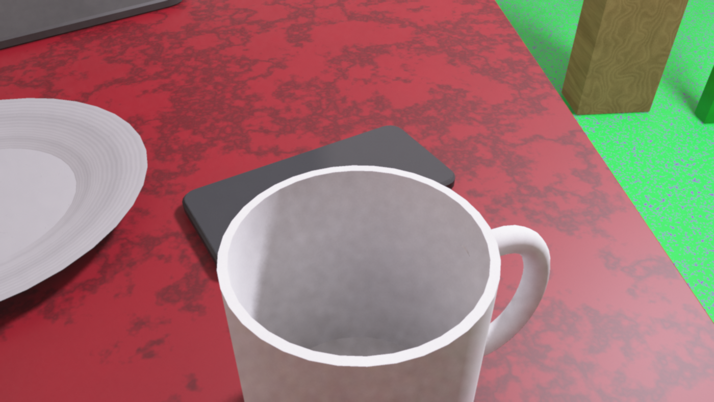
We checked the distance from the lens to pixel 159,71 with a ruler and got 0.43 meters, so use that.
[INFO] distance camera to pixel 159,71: 0.43 meters
